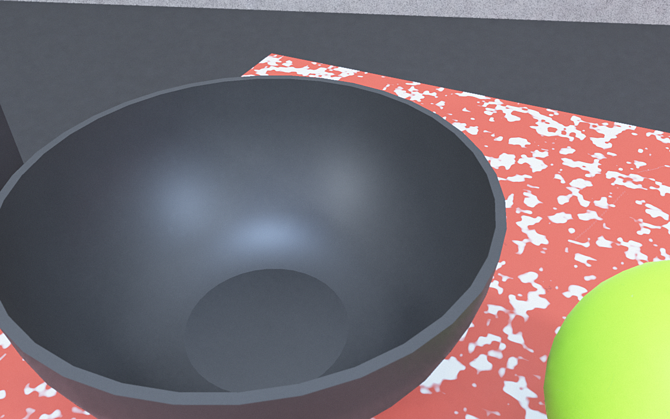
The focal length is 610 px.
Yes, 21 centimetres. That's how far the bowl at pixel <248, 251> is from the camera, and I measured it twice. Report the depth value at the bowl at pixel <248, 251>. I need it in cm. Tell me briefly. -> The distance between the lens and the bowl at pixel <248, 251> is 21 centimetres.
